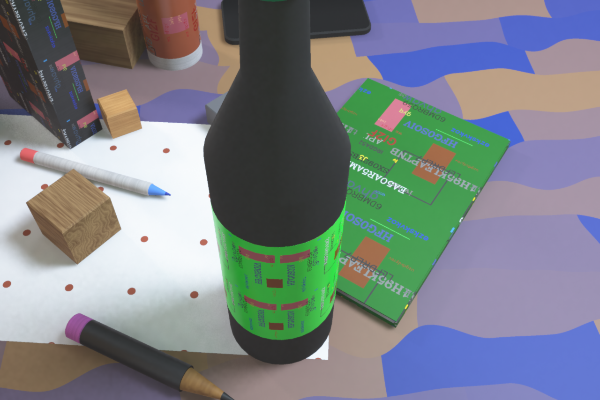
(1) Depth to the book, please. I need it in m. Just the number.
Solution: 0.539
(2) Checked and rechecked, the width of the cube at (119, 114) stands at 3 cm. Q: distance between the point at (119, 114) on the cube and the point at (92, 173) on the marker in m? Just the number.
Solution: 0.058
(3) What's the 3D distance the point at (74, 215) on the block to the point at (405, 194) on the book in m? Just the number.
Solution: 0.257
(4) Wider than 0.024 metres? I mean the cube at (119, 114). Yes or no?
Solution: yes
